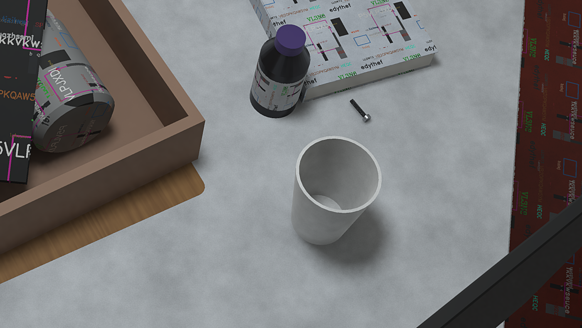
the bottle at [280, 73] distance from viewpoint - 1.01 m.
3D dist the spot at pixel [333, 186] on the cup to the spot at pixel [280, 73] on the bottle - 0.126 m.
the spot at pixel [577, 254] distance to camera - 1.977 m.
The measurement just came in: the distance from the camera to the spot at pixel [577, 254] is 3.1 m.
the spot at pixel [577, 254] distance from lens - 3.1 m.
